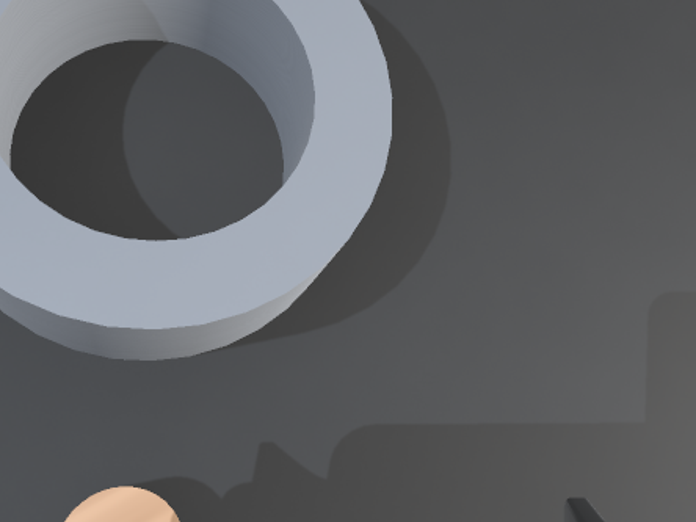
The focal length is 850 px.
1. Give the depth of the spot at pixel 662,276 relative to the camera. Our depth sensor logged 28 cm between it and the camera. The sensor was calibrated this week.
28 cm
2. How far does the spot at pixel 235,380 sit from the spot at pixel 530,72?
14.3 cm
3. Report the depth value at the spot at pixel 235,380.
24 cm
